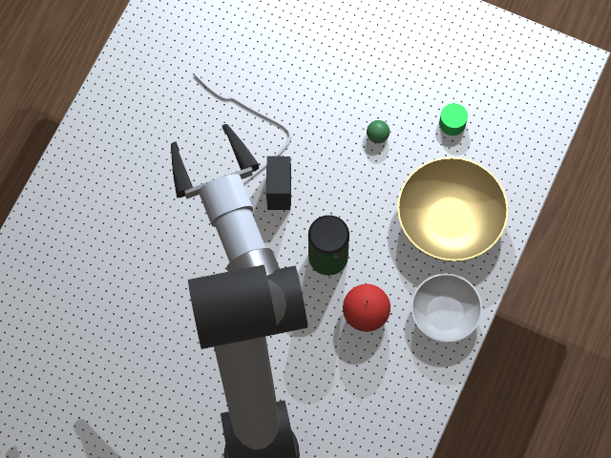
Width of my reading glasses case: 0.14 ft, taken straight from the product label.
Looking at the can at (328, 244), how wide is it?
Approximately 0.2 ft.
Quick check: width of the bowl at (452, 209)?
roughly 0.6 ft
